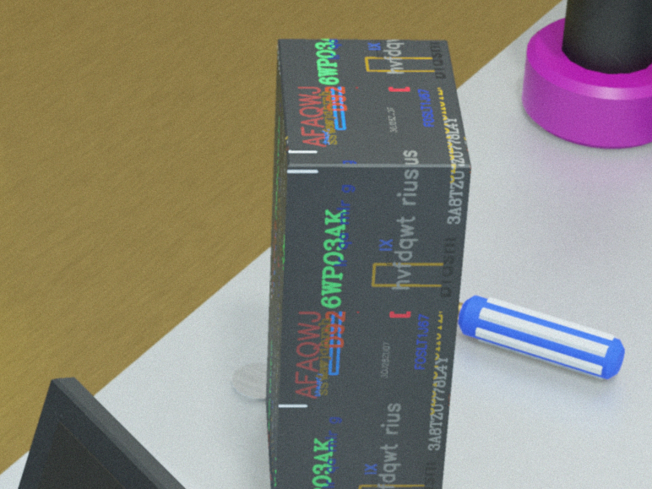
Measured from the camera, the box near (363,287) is 864 millimeters away.
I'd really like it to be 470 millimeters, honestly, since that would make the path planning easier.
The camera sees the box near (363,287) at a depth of 864 millimeters.
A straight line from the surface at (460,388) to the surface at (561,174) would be 180 millimeters long.
